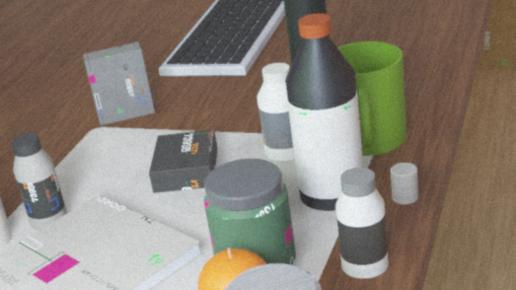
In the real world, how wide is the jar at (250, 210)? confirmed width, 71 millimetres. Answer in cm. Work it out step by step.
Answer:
Real span ≈ 7.1 cm, as given
Answer: 7.1 cm
